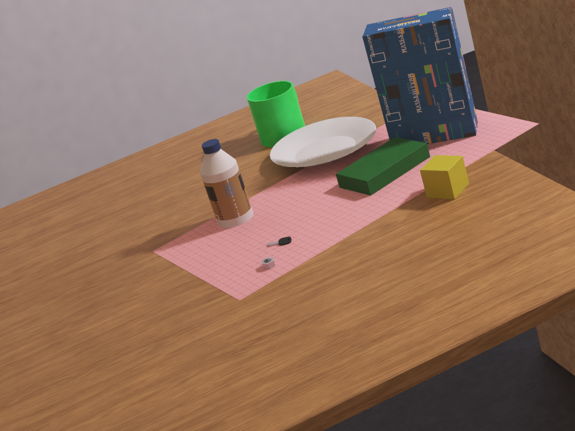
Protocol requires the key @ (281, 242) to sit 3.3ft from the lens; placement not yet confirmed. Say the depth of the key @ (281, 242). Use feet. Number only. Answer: 6.1
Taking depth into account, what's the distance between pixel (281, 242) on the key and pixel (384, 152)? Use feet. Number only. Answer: 0.9
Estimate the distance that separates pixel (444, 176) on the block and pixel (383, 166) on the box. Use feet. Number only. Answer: 0.5
